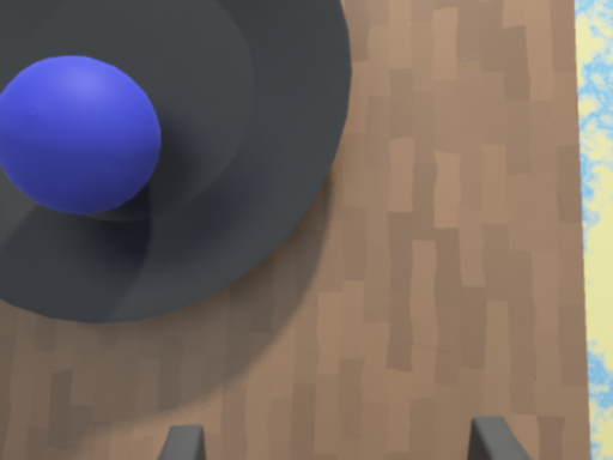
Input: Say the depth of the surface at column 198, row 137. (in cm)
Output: 26.2cm
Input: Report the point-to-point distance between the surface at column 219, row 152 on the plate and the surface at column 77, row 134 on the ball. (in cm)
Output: 7.3cm
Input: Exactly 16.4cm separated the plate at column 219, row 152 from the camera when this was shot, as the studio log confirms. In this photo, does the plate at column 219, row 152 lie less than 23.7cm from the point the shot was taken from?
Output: Yes
